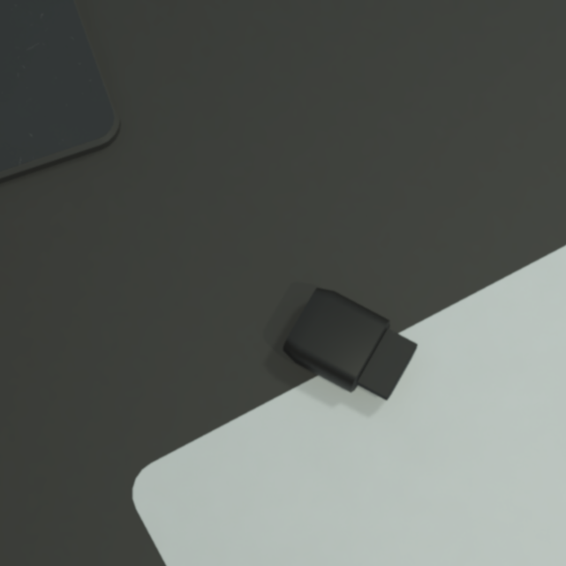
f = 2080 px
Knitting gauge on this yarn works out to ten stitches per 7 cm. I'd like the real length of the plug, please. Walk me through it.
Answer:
Distance: about 75.5 cm
Edges: (298, 318), (403, 374)
Apparent span = sqrt((403 - 298)^2 + (374 - 318)^2) = 119 px
Real span = distance * apparent span / focal length = 75.5 * 119 / 2080 = 4.3 cm
